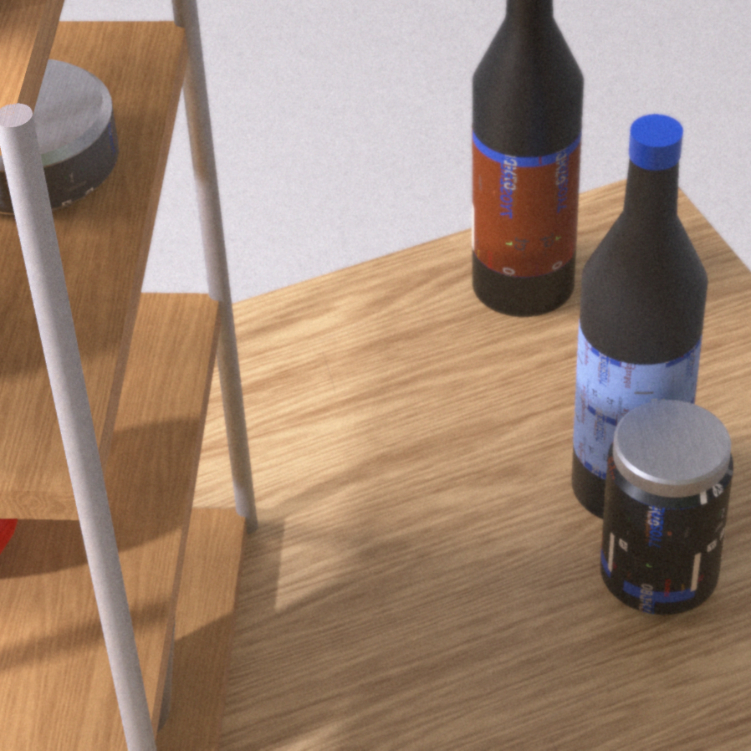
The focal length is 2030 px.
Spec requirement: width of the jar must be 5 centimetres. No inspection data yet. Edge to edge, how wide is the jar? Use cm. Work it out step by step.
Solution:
Distance from the camera: about 123.5 cm
Edge pixels: (604, 502), (727, 512)
Apparent size = sqrt((727 - 604)^2 + (512 - 502)^2) = 123 px
Physical size = distance from the camera * apparent size / focal length = 123.5 * 123 / 2030 = 7.5 cm
